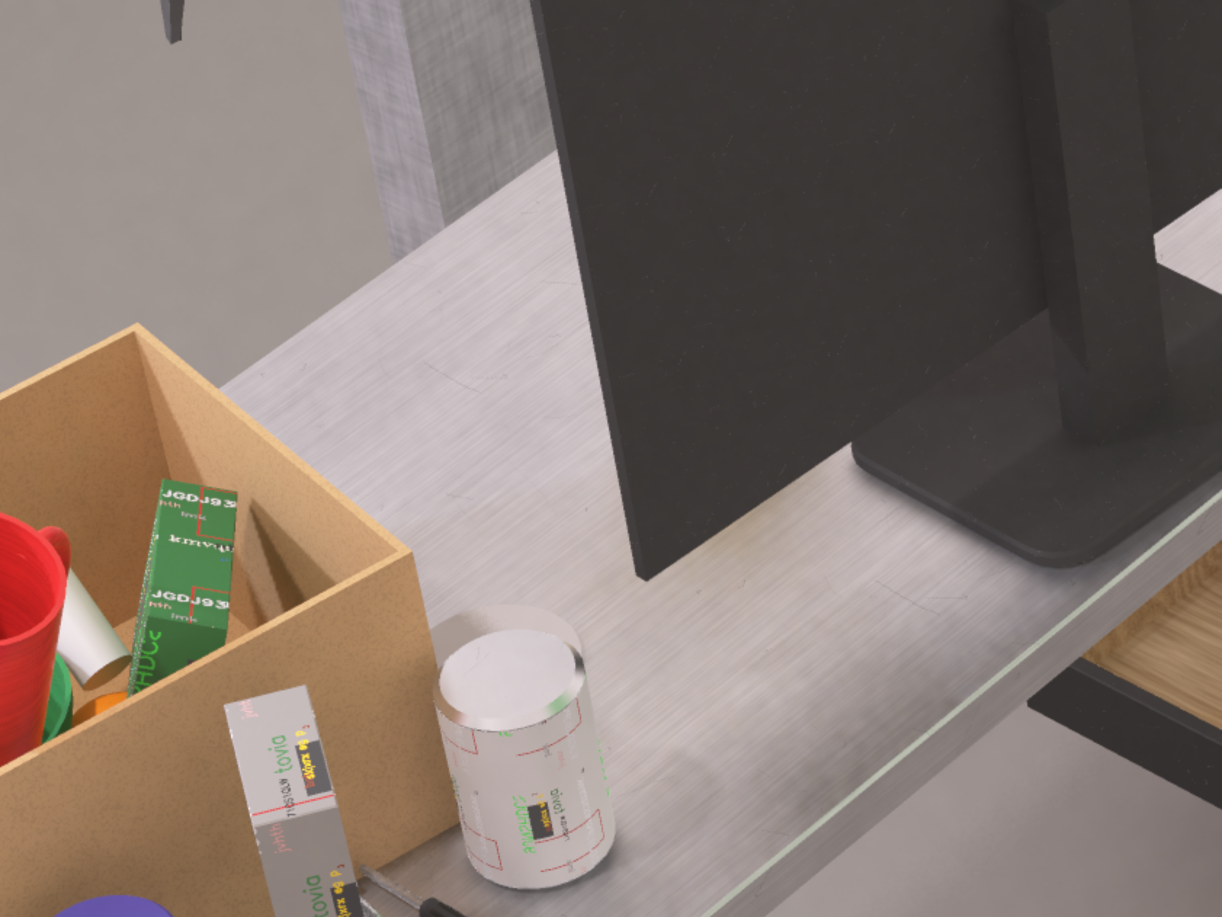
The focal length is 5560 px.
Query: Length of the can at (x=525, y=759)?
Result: Probably 0.13 metres.
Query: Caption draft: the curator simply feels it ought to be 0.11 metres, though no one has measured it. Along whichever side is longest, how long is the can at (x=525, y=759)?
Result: It comes to about 0.13 metres.
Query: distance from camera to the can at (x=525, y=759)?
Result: I'd estimate 2.65 metres.
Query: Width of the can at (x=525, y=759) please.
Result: roughly 0.07 metres
